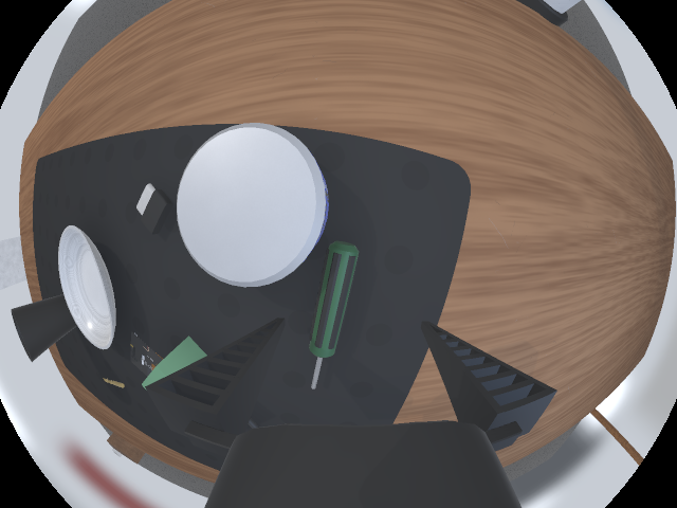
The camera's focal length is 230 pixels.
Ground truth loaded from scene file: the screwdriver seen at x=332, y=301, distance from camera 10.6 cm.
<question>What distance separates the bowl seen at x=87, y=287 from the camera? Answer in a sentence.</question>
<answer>The camera is 12.2 cm from the bowl seen at x=87, y=287.</answer>
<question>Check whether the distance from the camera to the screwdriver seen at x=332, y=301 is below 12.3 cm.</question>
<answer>Yes.</answer>
